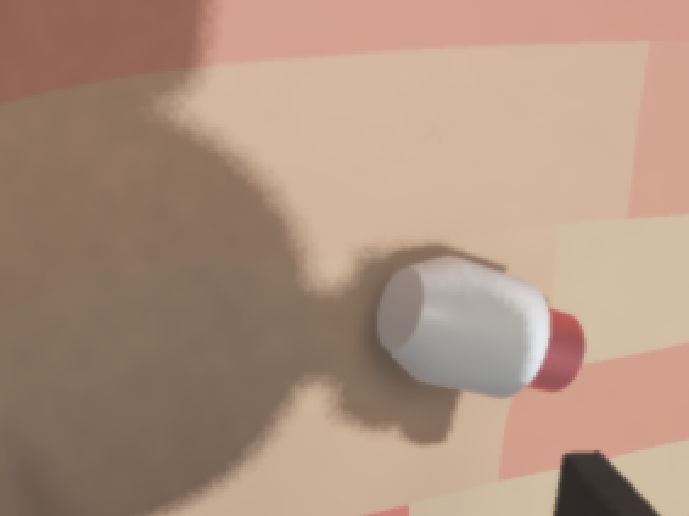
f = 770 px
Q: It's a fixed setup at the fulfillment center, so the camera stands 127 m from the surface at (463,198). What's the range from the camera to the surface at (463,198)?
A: I think there's been a mix-up: it looks like 127 millimetres, not 127 m.
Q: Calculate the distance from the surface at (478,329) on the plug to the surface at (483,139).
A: 31 millimetres
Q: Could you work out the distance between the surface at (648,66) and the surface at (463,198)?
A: 40 millimetres
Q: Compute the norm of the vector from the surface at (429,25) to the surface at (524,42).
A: 16 millimetres
